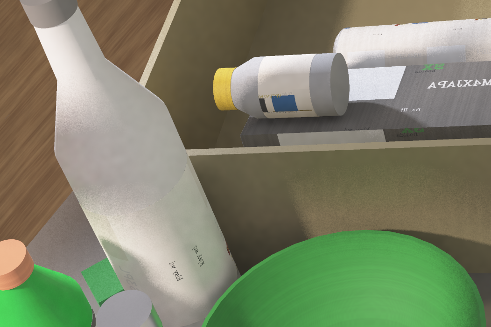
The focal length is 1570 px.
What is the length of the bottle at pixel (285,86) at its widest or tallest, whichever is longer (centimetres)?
Approximately 9.5 centimeters
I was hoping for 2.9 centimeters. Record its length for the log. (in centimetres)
Approximately 9.5 centimeters
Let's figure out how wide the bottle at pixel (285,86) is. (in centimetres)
Approximately 4.3 centimeters
